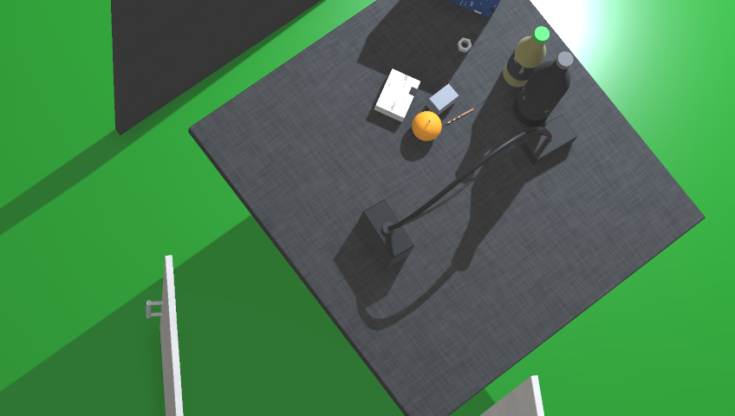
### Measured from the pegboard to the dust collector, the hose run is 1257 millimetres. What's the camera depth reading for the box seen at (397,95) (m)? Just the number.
3.52

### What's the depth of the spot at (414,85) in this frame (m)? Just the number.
3.53

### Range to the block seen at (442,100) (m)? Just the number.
3.52

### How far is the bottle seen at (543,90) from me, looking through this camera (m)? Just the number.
3.38

